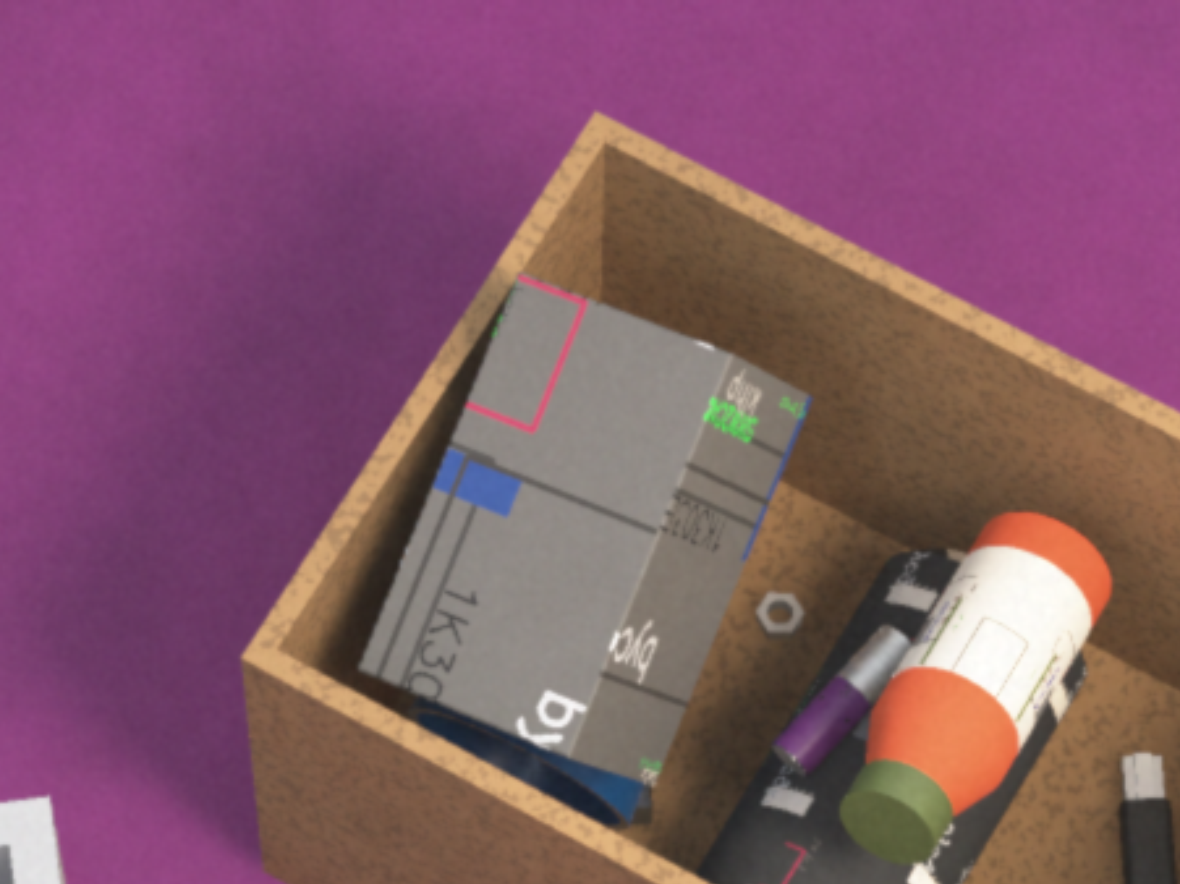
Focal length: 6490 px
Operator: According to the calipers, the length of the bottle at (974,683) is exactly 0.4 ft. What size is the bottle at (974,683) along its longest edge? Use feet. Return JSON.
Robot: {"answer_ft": 0.4}
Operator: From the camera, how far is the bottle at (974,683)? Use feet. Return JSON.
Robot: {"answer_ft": 6.4}
